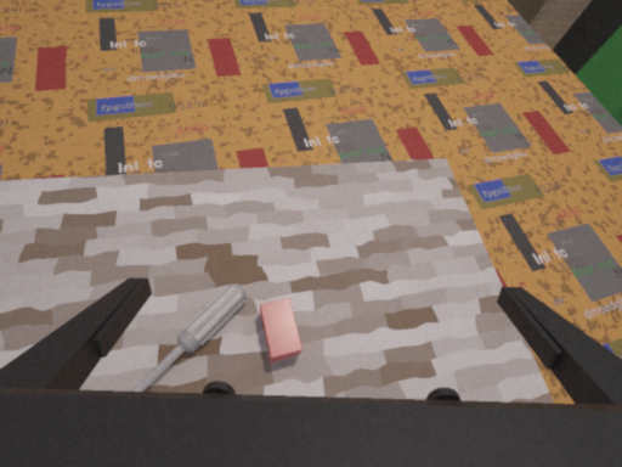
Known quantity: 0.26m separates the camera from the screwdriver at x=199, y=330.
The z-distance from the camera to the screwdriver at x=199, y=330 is 0.26m.
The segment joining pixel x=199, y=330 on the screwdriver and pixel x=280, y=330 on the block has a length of 0.06m.
